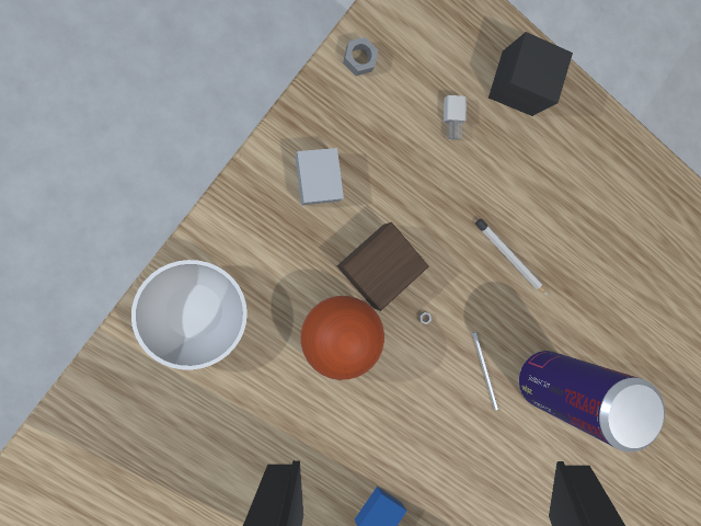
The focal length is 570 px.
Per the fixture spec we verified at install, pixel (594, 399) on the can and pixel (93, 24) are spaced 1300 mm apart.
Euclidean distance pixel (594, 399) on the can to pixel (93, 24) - 1300 mm.
